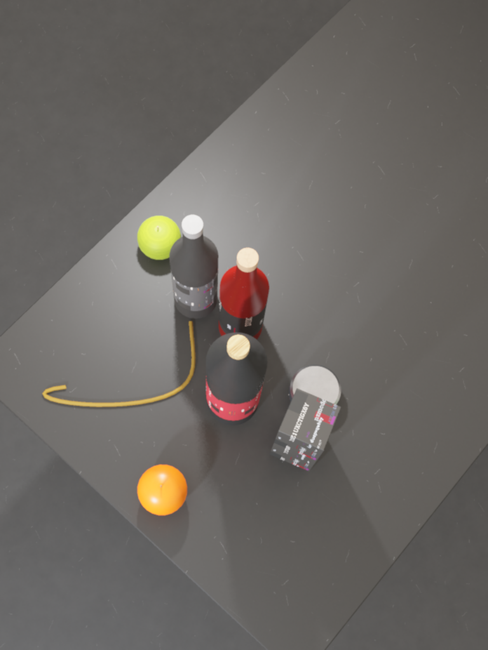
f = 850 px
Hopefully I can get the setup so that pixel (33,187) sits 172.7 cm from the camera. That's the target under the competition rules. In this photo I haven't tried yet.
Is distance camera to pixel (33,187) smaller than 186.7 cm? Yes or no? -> No.
